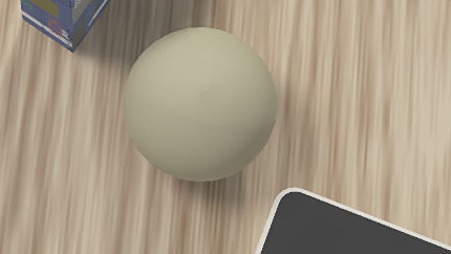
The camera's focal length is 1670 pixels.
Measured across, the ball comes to 66mm.
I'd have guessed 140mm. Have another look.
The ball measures 66mm across.
